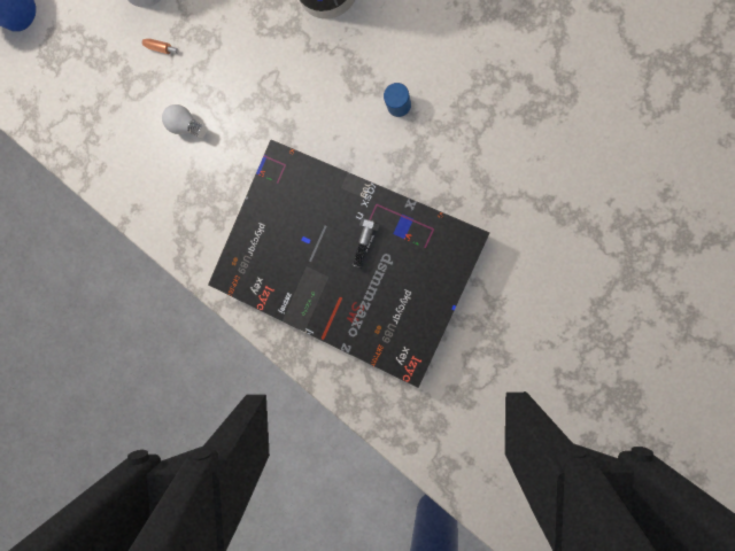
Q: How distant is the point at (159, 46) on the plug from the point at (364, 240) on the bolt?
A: 311 millimetres.
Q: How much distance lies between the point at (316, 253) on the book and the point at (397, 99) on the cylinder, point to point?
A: 163 millimetres.
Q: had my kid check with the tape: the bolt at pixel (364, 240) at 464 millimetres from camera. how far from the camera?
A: 464 millimetres.
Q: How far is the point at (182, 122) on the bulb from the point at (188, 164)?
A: 45 millimetres.
